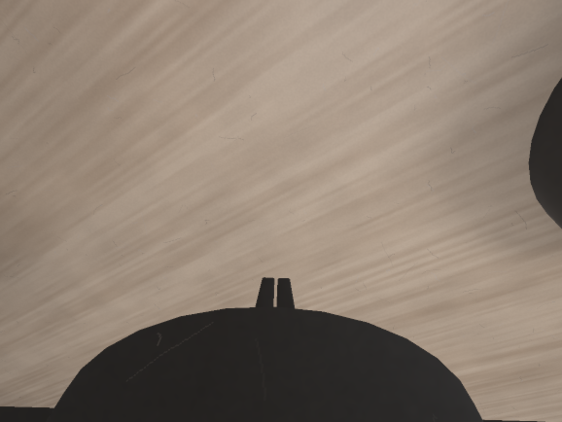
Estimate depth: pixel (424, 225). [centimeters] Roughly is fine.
16 cm.

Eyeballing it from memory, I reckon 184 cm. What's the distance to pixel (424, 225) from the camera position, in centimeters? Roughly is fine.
16 cm.

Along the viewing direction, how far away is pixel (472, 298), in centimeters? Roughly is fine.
18 cm.

